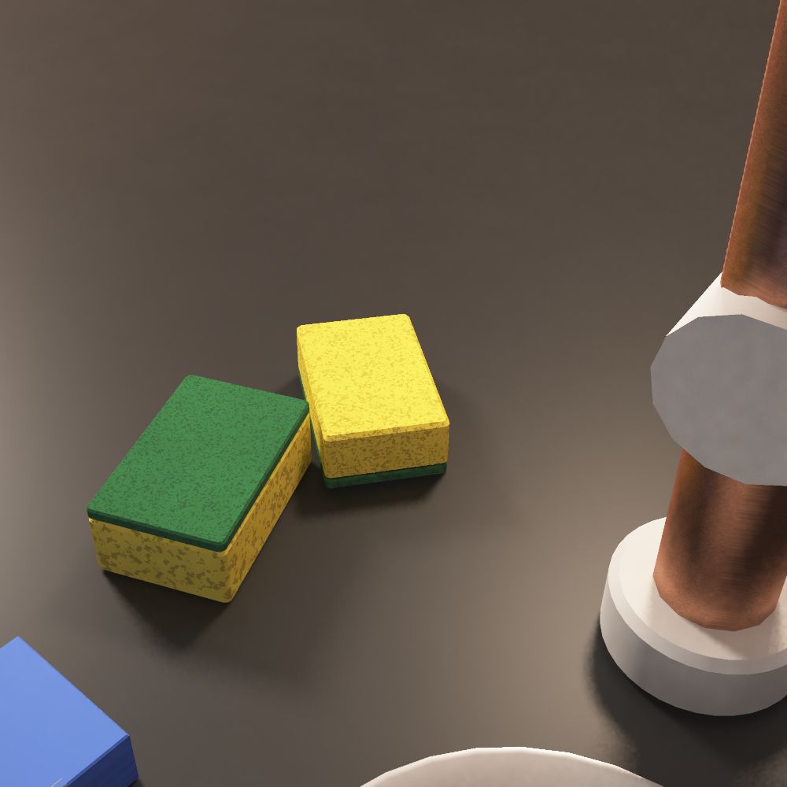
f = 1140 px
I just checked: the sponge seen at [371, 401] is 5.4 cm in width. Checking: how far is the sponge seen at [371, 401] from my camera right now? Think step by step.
Real size = 5.4 cm (from the question)
Edge pixels: (309, 407), (436, 390)
Size in pixels = sqrt((436 - 309)^2 + (407 - 390)^2) = 128 px
Depth = focal length * real size / size in pixels = 1140 * 5.4 / 128 = 48.1 cm
